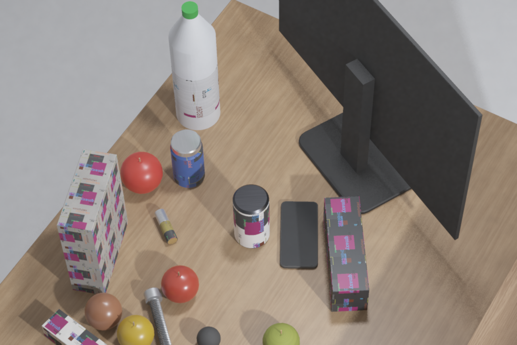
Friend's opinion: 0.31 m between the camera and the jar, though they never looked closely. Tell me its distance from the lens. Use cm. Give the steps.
Physical span ≈ 5.9 cm
Opposite edges: (171, 160), (203, 156)
Apparent span = √((203 - 171)² + (160 - 156)²) = 32 px
Focal length ≈ 1370 px
Depth = focal length × physical span / apparent span = 1370 × 5.9 / 32 = 252.6 cm
